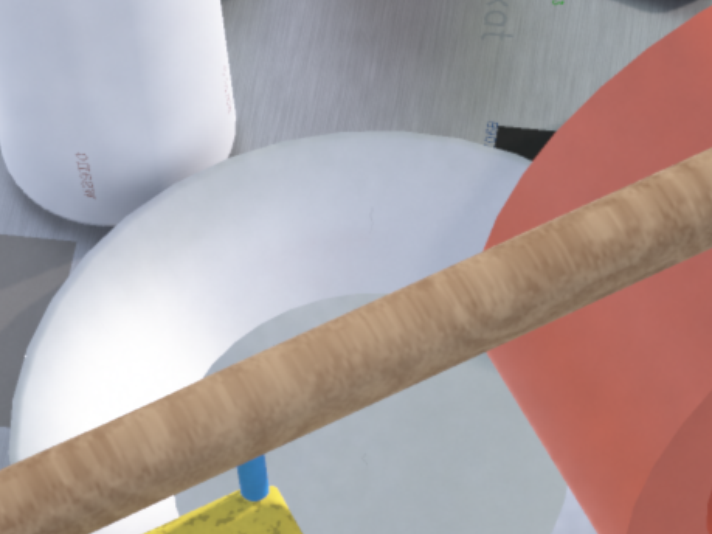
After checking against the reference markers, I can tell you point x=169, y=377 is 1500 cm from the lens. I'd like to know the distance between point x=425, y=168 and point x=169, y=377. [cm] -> 9.1 cm
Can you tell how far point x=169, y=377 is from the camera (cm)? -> 1500 cm can't be right. It looks like about 98.2 cm.
